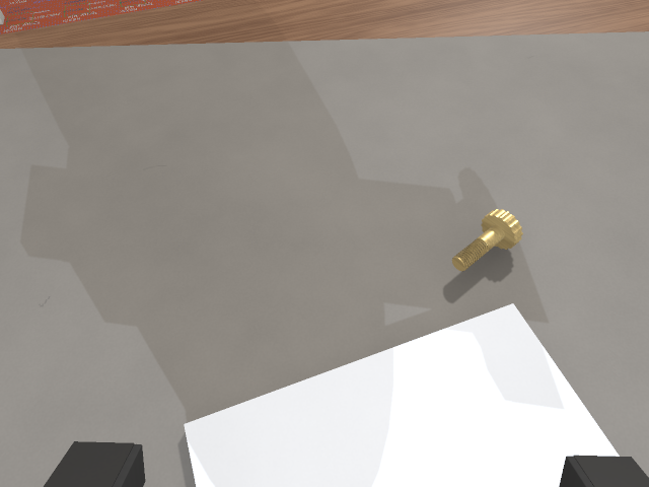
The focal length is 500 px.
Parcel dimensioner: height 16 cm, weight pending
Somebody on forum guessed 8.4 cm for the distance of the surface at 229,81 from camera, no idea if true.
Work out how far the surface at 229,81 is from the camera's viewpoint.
24.7 cm
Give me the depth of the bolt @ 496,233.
17.3 cm
